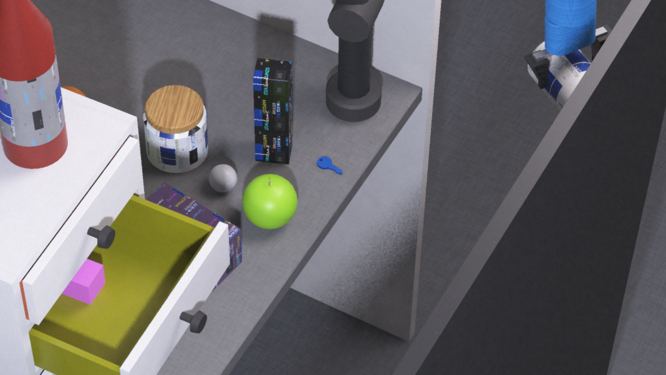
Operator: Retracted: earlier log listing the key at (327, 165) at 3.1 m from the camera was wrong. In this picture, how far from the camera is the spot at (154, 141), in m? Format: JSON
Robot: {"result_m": 2.7}
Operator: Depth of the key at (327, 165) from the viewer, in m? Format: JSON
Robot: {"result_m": 2.8}
